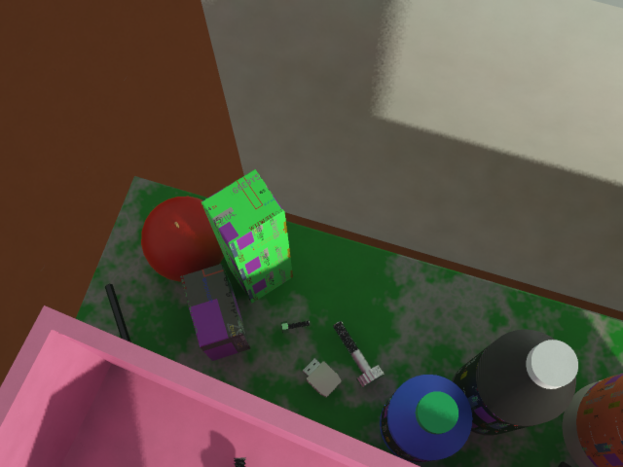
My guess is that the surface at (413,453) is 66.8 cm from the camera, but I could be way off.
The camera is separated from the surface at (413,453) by 59.1 cm.
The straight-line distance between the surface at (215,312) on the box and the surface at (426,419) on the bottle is 19.5 cm.
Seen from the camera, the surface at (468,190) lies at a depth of 109.1 cm.
